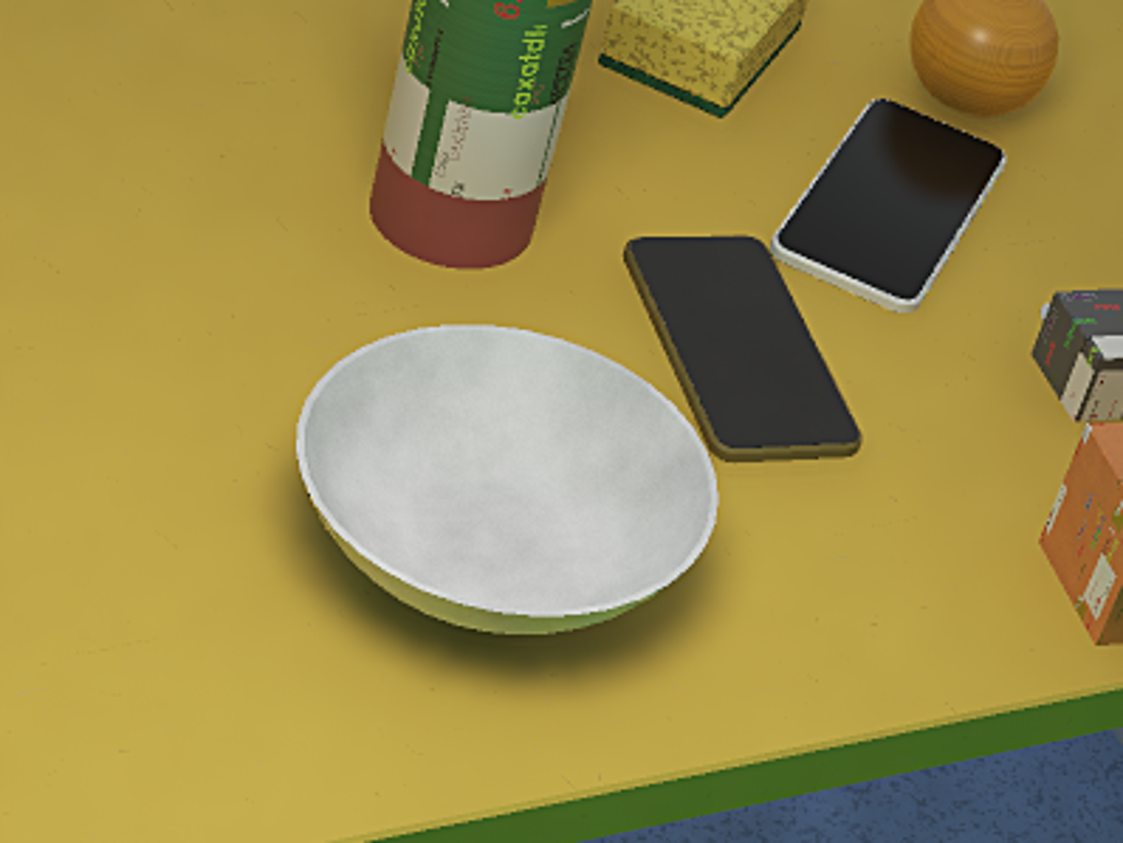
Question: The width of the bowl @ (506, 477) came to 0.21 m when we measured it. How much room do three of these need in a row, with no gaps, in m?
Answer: Going by the figure you gave, it's 0.63 m.

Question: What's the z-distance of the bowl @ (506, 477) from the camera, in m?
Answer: 1.59 m from the camera.

